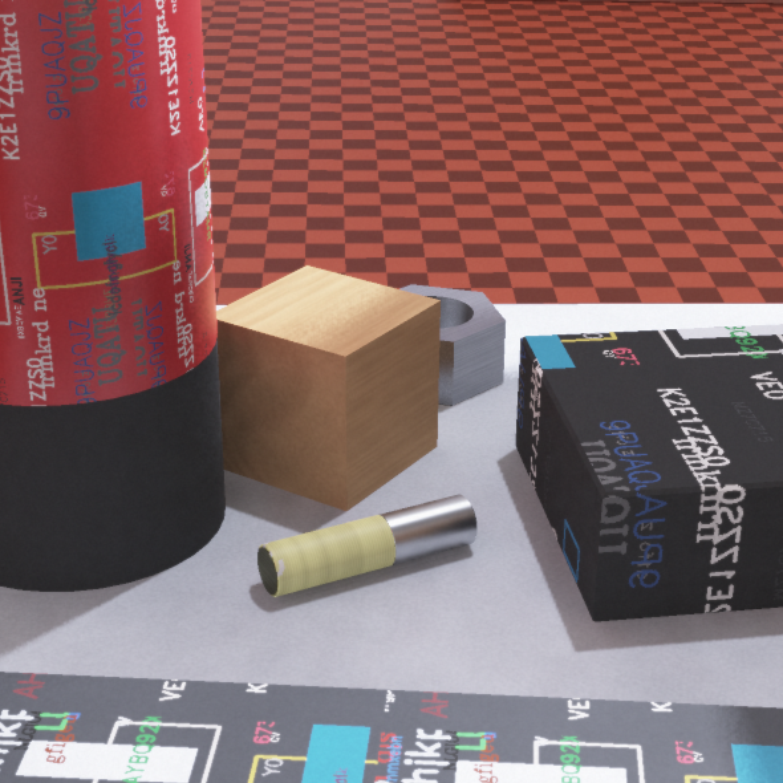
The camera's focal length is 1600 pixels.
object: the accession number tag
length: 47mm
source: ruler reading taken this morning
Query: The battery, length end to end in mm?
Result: 45mm.
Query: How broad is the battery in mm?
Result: Approximately 10mm.
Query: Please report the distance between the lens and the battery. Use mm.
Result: It's roughly 311mm from the lens.
